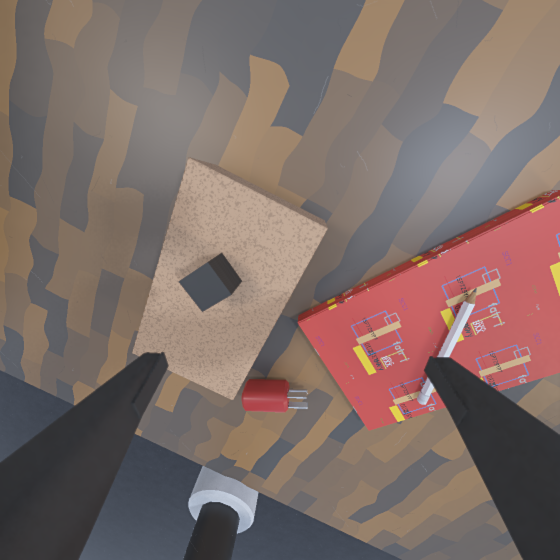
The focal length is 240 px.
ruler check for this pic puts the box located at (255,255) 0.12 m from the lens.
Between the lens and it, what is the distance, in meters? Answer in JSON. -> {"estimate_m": 0.12}
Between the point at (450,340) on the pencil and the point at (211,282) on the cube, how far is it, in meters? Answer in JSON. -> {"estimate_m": 0.139}
